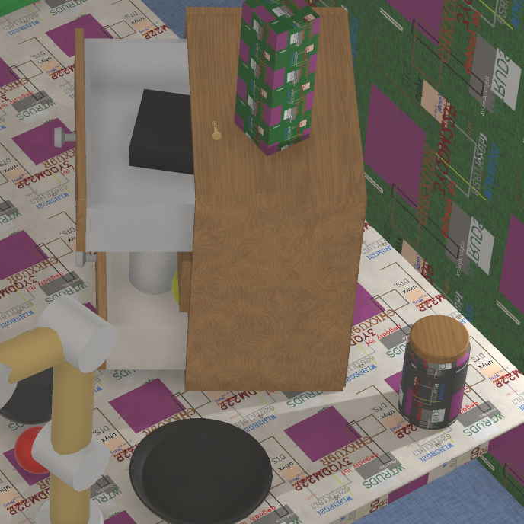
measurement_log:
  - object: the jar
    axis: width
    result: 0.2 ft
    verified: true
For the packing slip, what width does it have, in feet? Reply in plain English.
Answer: 0.2 ft
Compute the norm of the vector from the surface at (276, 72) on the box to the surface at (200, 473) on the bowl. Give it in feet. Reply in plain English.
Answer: It comes to 1.3 ft.
